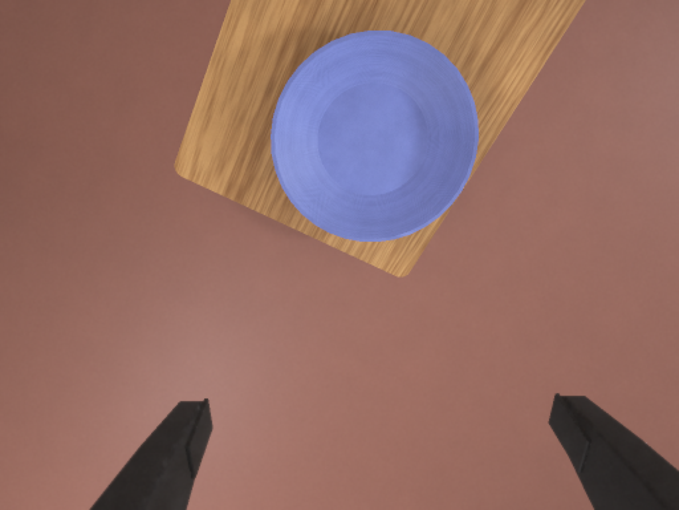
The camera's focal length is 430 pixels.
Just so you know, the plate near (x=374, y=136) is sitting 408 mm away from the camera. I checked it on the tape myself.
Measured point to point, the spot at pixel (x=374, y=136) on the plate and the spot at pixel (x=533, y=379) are 363 mm apart.
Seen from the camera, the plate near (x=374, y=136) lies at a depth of 408 mm.
